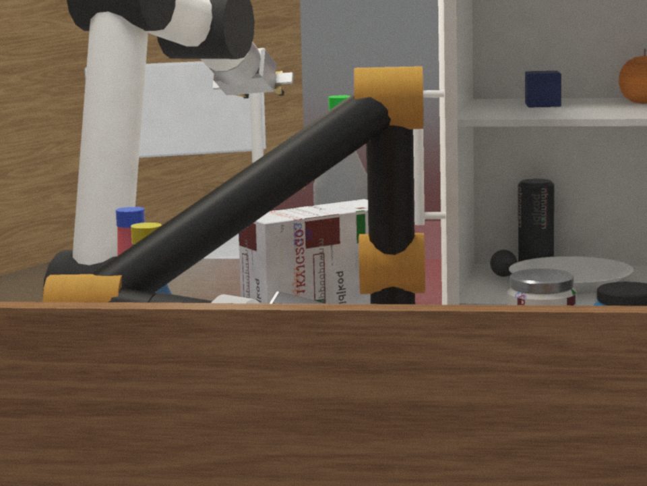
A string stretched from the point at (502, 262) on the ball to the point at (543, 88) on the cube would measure 261 mm.
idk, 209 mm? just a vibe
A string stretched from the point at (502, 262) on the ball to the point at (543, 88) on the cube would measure 261 mm.
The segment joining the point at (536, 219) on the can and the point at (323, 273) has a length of 664 mm.
